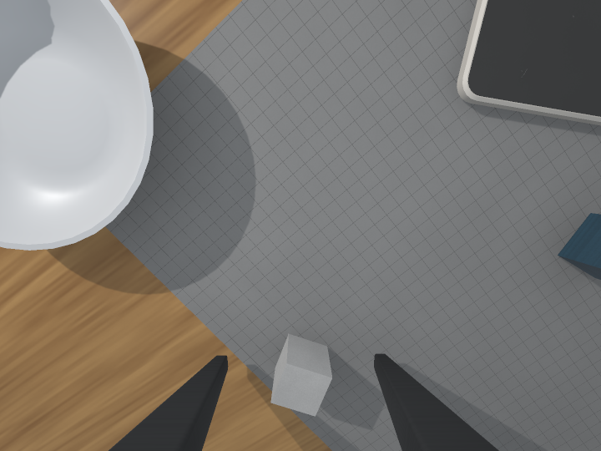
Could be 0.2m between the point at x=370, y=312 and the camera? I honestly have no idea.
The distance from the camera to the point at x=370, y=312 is 0.169m.
